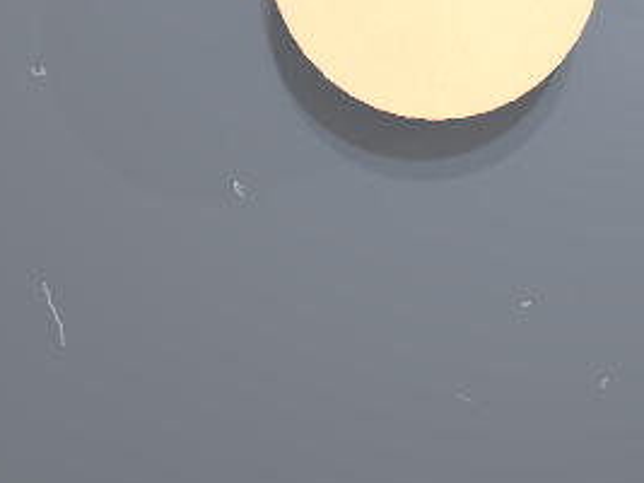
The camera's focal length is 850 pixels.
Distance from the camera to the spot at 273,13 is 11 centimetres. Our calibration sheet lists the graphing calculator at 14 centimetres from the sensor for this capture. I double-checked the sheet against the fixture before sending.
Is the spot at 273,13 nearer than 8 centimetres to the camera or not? No
